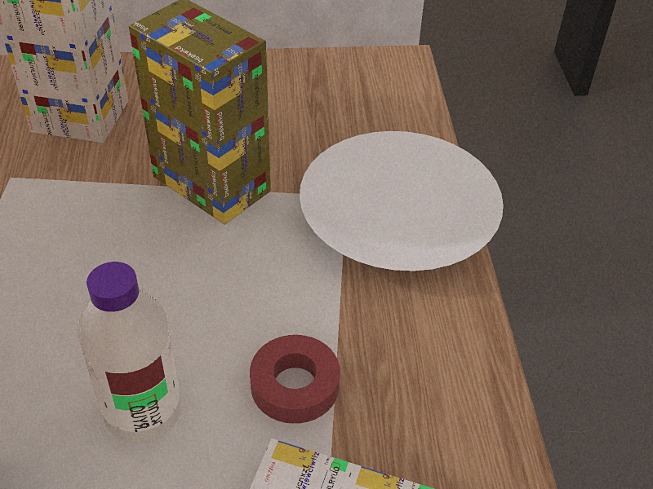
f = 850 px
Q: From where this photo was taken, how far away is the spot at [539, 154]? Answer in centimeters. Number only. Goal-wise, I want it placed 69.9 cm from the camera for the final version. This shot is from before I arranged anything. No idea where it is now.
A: 189.4
